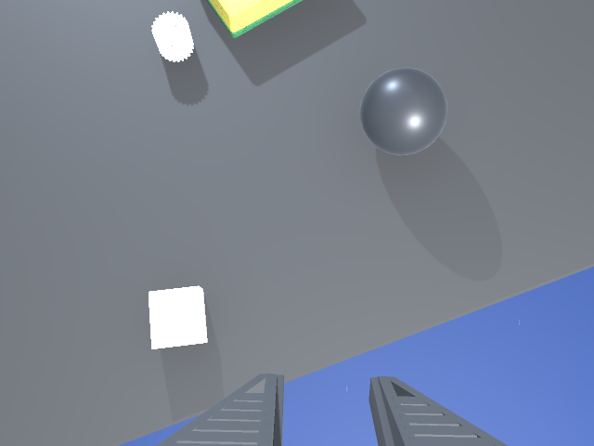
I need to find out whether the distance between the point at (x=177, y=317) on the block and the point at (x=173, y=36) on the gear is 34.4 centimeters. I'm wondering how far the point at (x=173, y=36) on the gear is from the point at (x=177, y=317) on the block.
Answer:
18.8 centimeters.
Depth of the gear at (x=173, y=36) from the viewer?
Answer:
35.1 centimeters.
